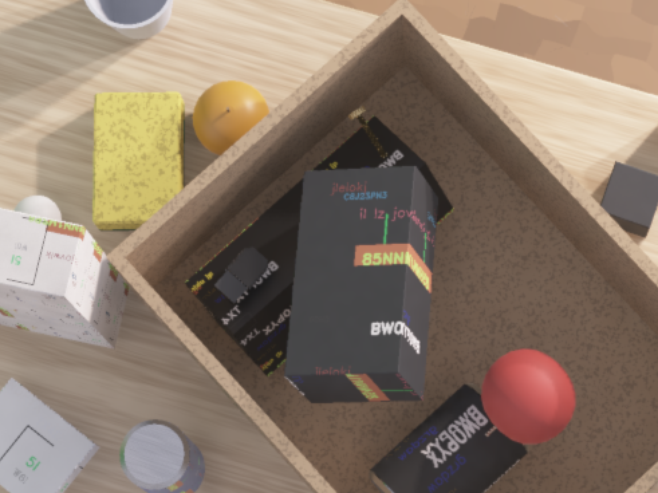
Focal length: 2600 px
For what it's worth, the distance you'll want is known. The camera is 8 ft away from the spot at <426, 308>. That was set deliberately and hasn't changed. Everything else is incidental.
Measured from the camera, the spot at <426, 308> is 8 ft away.
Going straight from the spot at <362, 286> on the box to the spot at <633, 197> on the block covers 1 ft.
